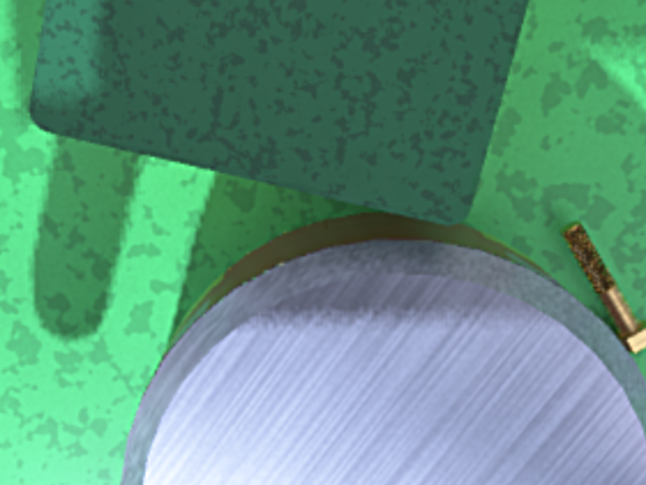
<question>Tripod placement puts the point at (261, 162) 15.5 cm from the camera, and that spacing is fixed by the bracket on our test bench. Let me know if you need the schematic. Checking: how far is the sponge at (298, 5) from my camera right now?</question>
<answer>Depth: 15 cm.</answer>
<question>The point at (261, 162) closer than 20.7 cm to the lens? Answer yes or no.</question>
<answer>yes</answer>
